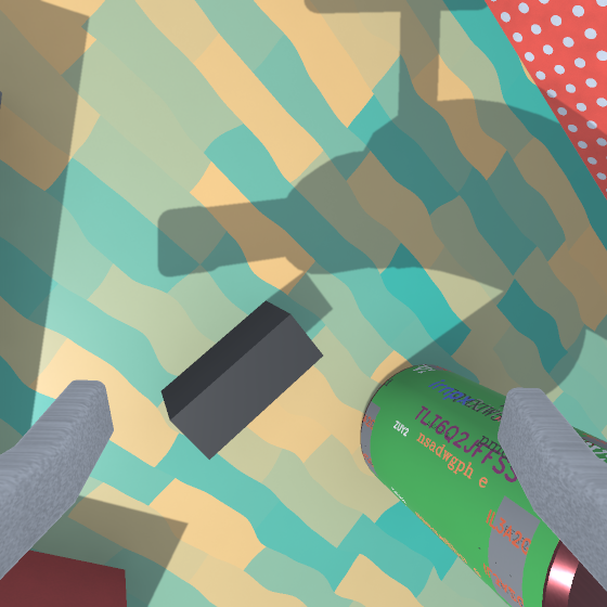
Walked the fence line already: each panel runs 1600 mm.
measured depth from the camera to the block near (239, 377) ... 190 mm.
